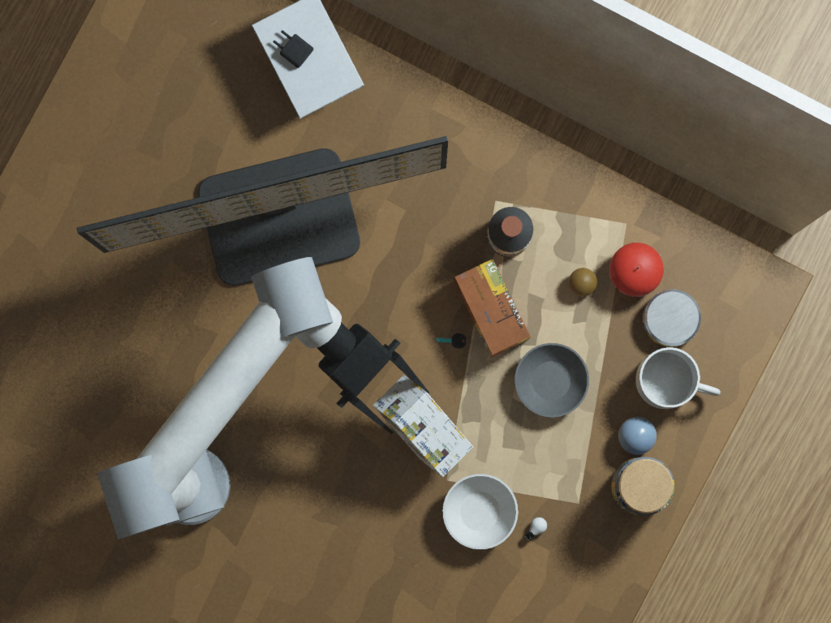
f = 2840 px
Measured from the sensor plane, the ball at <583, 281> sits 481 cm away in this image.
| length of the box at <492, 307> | 15 cm. |
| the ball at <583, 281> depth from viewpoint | 481 cm. |
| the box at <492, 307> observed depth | 477 cm. |
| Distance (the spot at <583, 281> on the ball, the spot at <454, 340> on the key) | 24 cm. |
